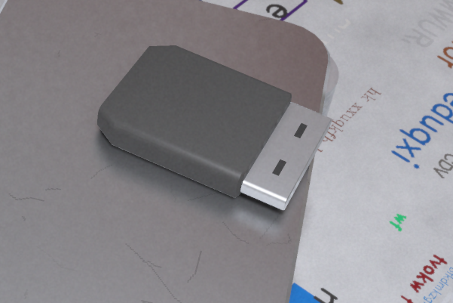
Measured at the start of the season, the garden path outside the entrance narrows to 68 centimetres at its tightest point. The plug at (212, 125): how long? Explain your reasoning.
Depth ≈ 26.9 cm
Edge pixels: (119, 83), (308, 165)
Size in the image = √((308 - 119)² + (165 - 83)²) = 206 px
Focal length ≈ 1070 px
Physical size = depth × size in the image / focal length = 26.9 × 206 / 1070 = 5.2 cm
